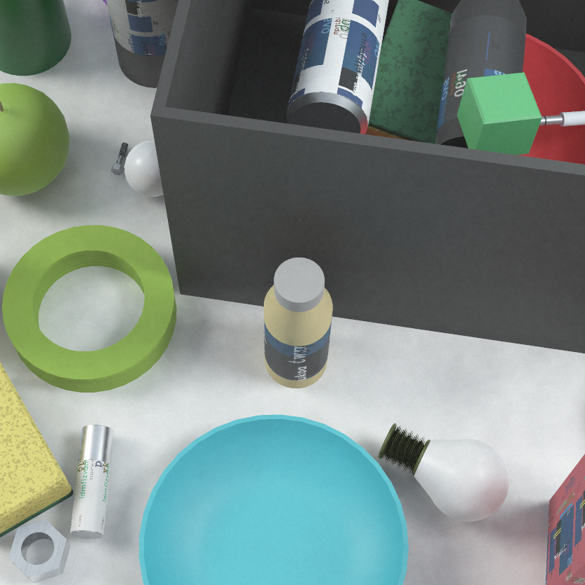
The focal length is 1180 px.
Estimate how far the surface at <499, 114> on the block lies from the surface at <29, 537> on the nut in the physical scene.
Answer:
388mm.
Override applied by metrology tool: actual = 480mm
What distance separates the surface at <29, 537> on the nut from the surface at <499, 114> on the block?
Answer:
480mm.
